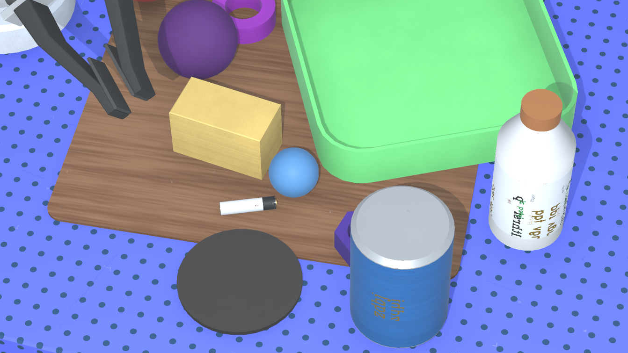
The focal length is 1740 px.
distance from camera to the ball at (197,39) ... 4.6 feet
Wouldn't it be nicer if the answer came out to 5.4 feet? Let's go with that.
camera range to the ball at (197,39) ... 4.6 feet
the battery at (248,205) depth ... 4.5 feet
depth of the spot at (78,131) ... 4.7 feet
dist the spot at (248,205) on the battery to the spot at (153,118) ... 0.4 feet
